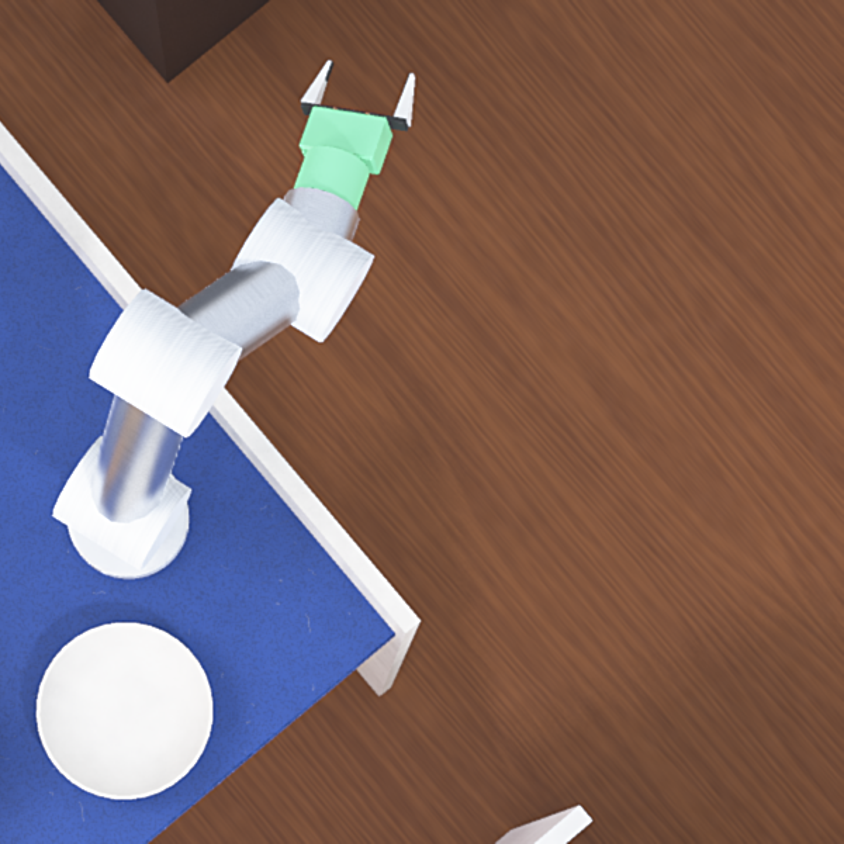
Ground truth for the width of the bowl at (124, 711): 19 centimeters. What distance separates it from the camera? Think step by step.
Physical size ≈ 19.0 cm (your figure)
Opposite edges: (37, 711), (211, 711)
Size in pixels = 211 − 37 = 174 px
Focal length ≈ 3320 px
Depth = focal length × physical size ÷ size in pixels = 3320 × 19.0 ÷ 174 = 362.5 cm
